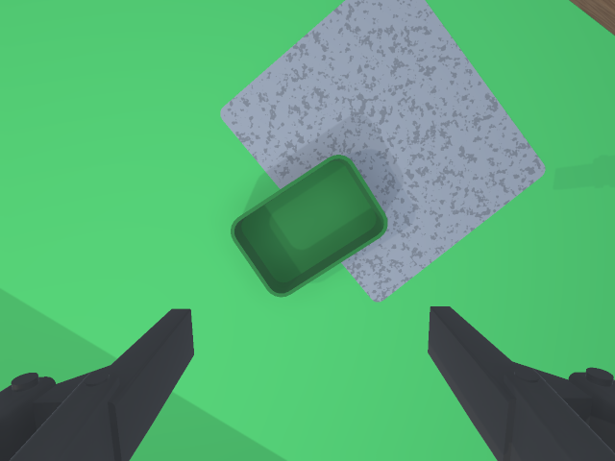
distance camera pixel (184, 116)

40.9 centimeters

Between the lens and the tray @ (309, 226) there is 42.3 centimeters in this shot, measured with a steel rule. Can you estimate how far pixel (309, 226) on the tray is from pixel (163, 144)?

19 centimeters

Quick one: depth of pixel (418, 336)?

44.6 centimeters

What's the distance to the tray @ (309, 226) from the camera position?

42.3 centimeters

